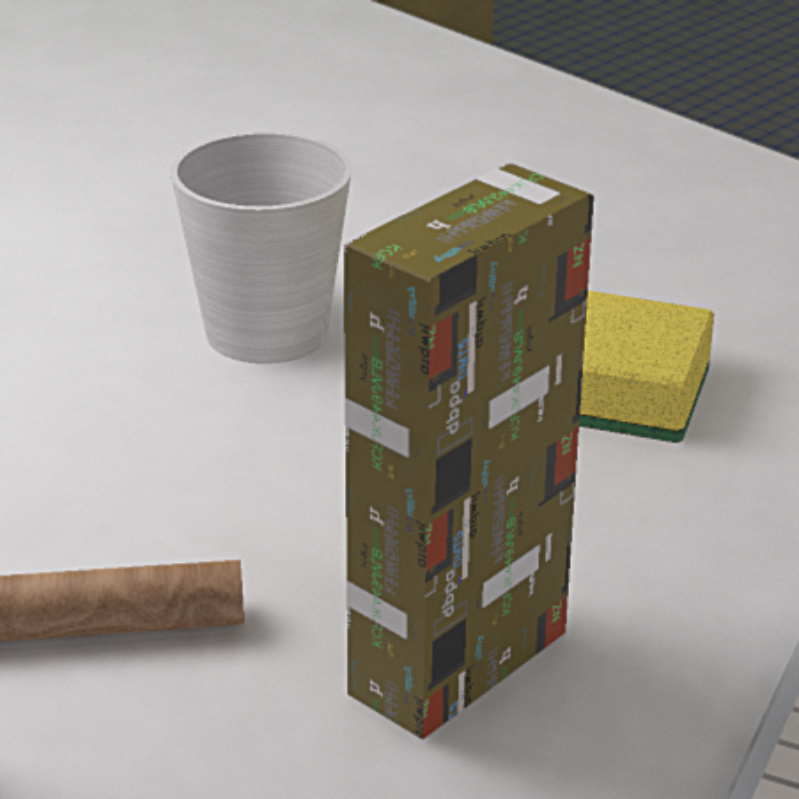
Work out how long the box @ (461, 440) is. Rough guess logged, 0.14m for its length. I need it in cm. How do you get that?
Depth: about 69.7 cm
Edges: (437, 726), (471, 181)
Size in pixels = sqrt((471 - 437)^2 + (726 - 181)^2) = 546 px
Focal length: about 2010 px
Real size = depth * size in pixels / focal length = 69.7 * 546 / 2010 = 18.9 cm
